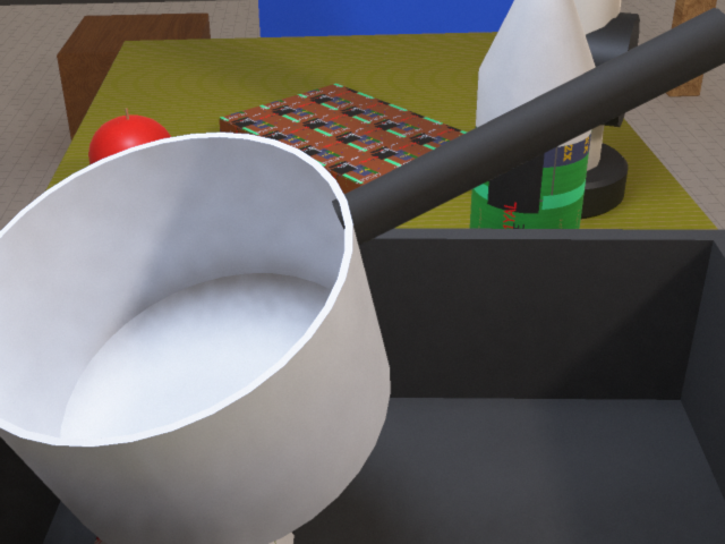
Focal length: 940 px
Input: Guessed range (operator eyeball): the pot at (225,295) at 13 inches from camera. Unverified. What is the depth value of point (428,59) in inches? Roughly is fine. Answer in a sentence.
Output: Point (428,59) sits about 49 inches away.
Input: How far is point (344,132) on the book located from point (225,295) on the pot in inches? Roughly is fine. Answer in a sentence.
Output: That's roughly 20 inches.
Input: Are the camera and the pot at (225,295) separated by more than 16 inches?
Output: Yes.
